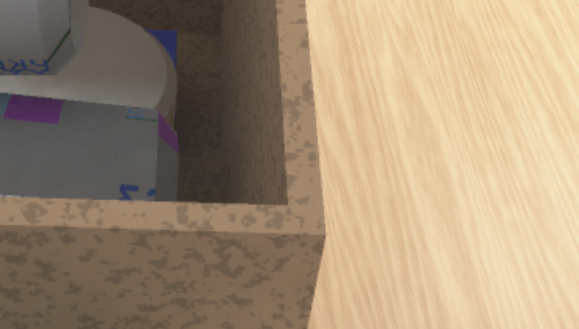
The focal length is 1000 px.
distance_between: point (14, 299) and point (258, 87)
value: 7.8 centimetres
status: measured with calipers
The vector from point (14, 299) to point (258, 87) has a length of 7.8 centimetres.
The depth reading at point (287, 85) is 15.7 centimetres.
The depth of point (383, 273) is 39.5 centimetres.
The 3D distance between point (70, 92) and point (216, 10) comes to 14.6 centimetres.
